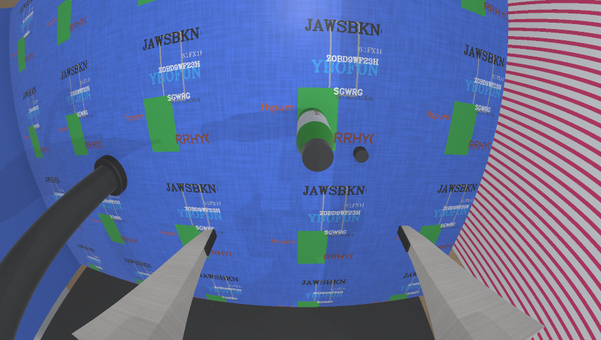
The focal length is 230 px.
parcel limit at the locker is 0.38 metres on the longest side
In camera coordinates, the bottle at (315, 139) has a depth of 0.22 metres.
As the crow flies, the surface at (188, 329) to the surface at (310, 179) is 0.58 metres.
